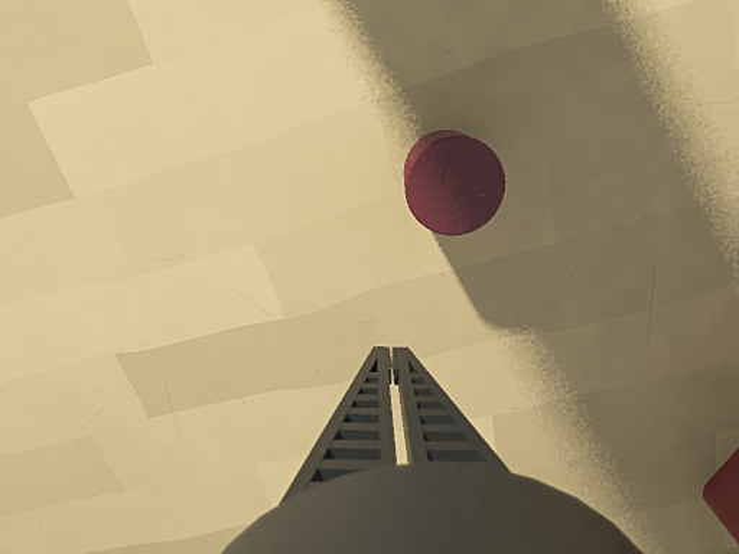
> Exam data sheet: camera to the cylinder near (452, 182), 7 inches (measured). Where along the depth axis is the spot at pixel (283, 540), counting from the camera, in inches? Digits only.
1.7
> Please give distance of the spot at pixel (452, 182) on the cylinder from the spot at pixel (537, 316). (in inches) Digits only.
4
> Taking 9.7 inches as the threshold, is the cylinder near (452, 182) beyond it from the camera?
no
